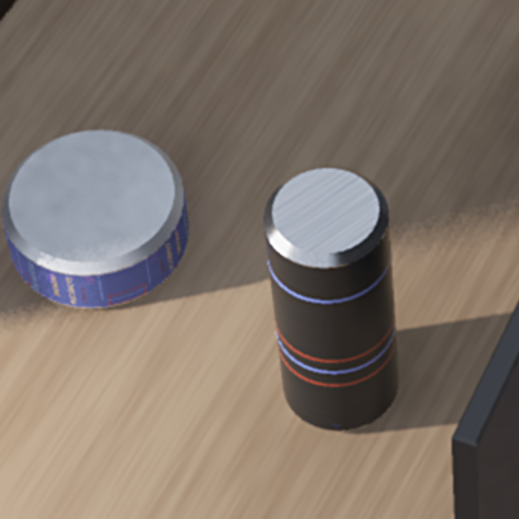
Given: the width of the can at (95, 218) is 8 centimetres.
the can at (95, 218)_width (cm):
8
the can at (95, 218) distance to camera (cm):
133
